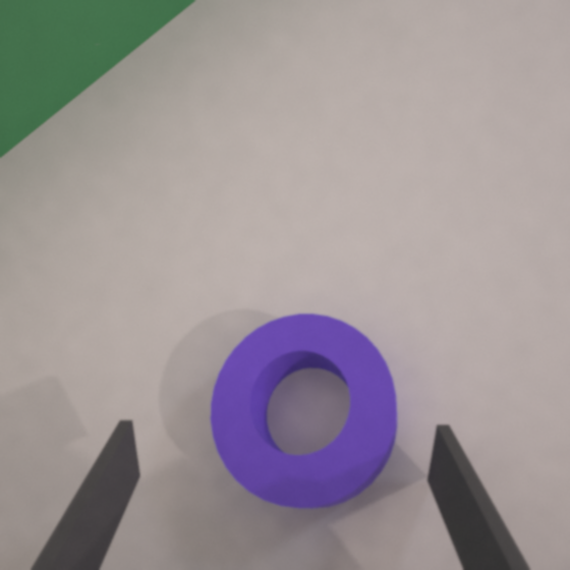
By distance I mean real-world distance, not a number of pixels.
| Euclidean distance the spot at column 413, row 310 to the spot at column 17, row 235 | 22.1 centimeters |
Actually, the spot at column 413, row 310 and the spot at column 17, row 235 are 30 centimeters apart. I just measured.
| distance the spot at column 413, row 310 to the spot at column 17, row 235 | 30 centimeters |
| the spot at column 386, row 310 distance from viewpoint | 20.6 centimeters |
